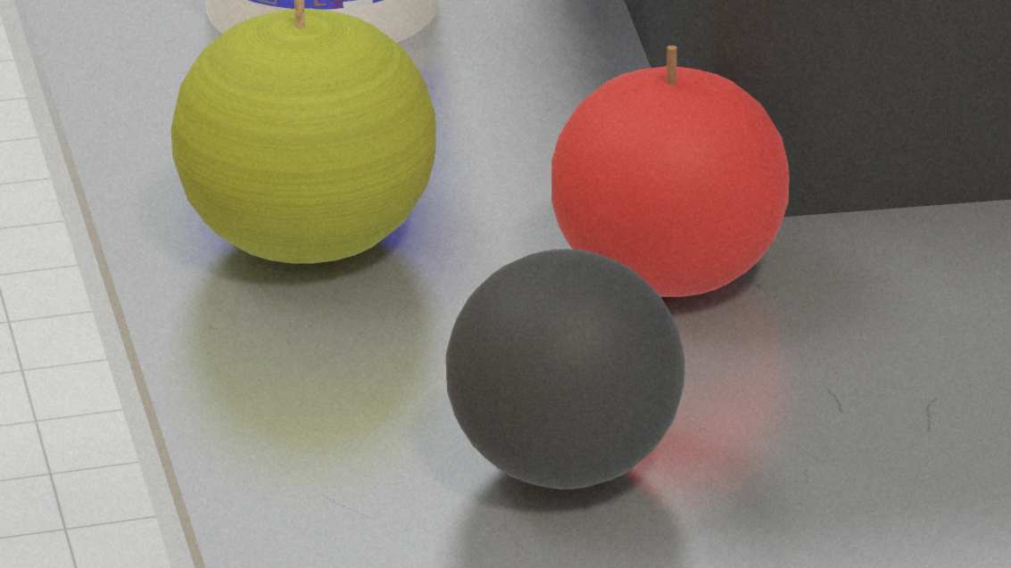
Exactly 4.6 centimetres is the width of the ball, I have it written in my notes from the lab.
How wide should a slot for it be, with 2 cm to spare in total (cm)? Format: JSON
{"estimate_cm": 6.6}

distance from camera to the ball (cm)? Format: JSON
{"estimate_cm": 74.5}

